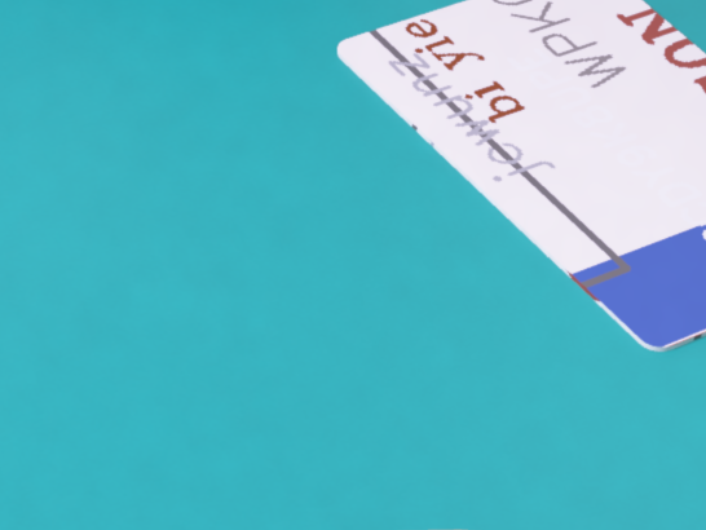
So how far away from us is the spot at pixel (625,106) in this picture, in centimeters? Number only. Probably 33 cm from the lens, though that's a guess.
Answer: 53.7
